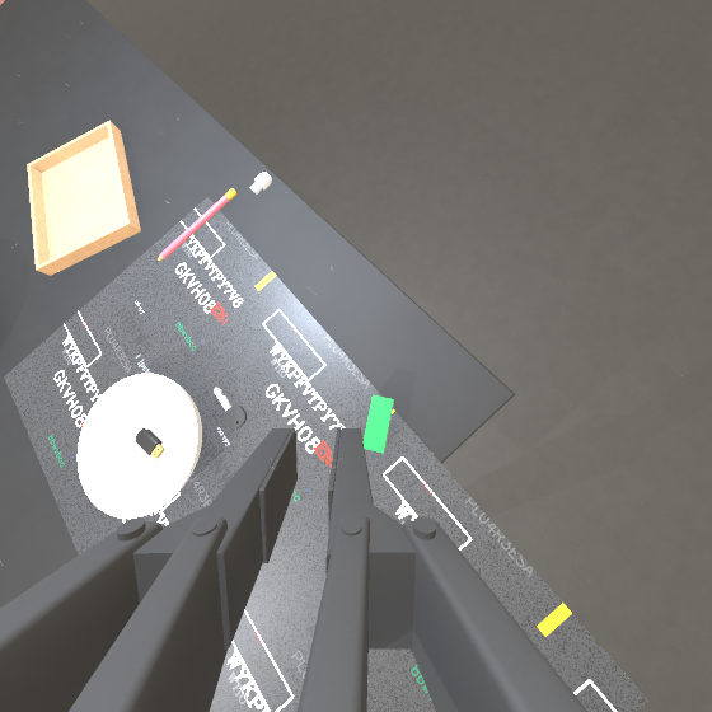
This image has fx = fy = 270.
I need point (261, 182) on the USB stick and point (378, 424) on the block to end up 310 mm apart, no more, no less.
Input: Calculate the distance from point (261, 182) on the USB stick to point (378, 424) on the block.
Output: 349 mm.
